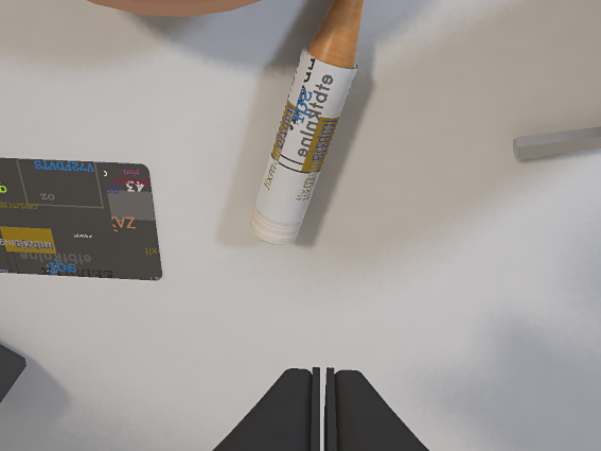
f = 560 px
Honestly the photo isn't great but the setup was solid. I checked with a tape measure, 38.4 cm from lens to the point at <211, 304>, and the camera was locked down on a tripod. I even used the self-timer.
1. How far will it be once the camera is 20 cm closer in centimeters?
18.4
